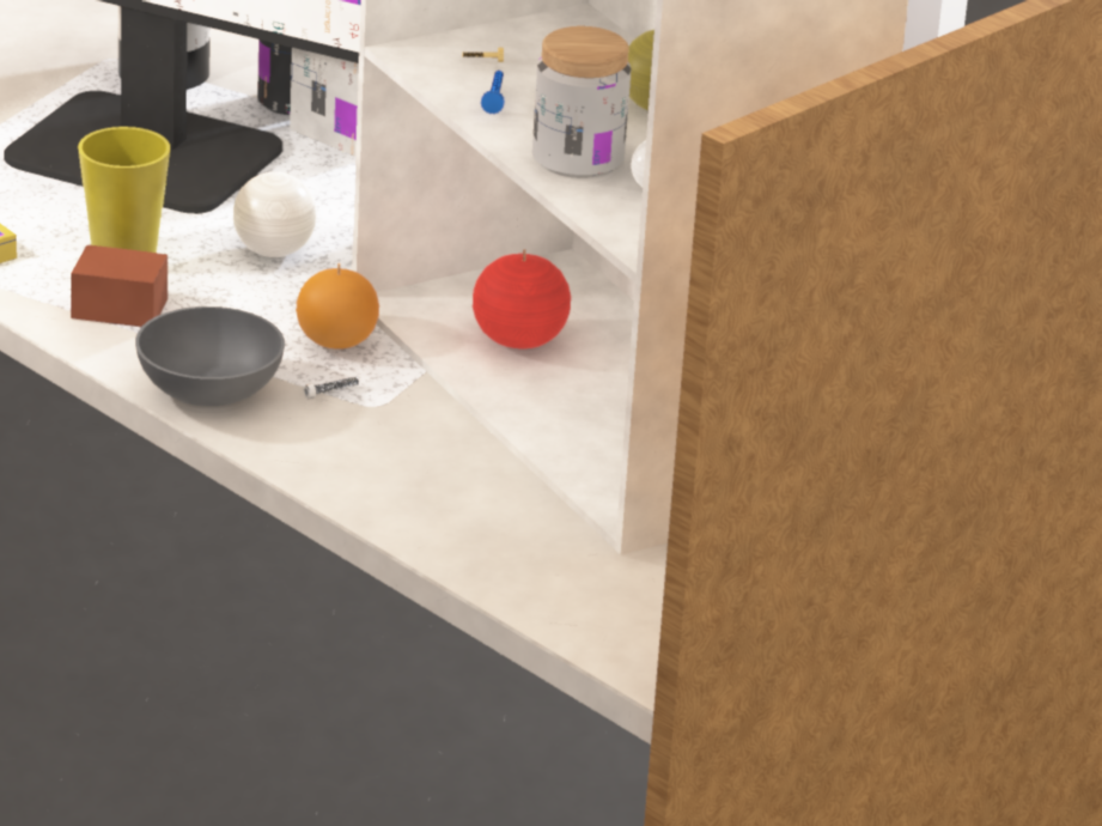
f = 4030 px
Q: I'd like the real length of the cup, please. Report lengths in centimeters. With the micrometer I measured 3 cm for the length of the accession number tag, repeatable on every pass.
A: 11 cm.
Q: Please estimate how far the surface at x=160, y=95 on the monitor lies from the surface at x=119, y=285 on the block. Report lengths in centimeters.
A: 32 cm.
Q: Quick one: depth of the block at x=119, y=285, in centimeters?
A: 340 cm.
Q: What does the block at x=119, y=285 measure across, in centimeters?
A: 8 cm.
